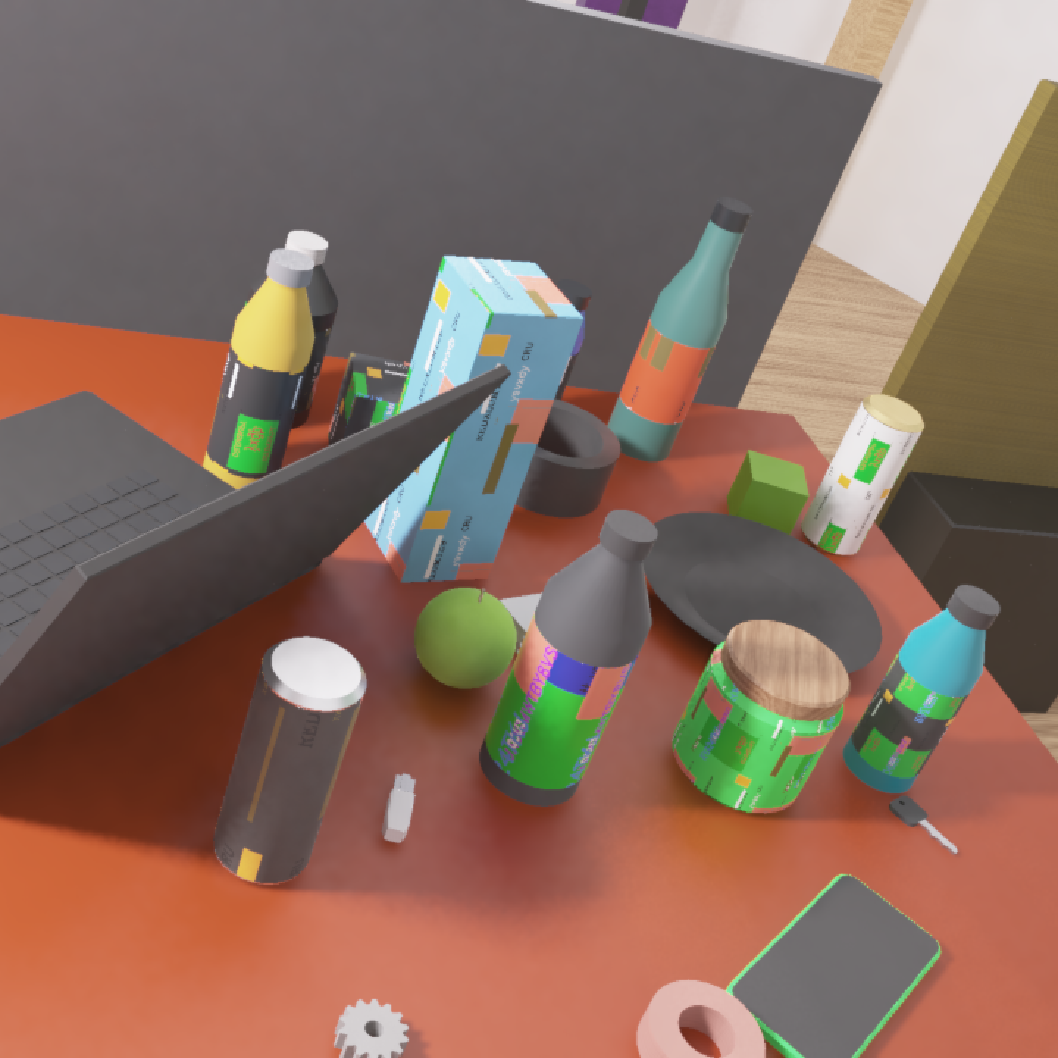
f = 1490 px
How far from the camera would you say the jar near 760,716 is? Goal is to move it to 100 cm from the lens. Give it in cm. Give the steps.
Real size ≈ 12.1 cm
Edges: (718, 802), (803, 632)
Size in the image = sqrt((803 - 718)^2 + (802 - 632)^2) = 190 px
Depth = focal length * real size / size in the image = 1490 * 12.1 / 190 = 94.9 cm
